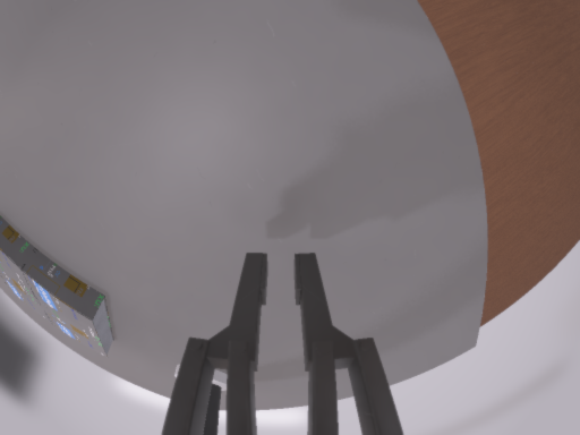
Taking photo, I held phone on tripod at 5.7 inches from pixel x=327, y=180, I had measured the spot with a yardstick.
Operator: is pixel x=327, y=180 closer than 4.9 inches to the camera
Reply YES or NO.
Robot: NO
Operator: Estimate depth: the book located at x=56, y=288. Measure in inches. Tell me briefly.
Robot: 7 inches from the camera.
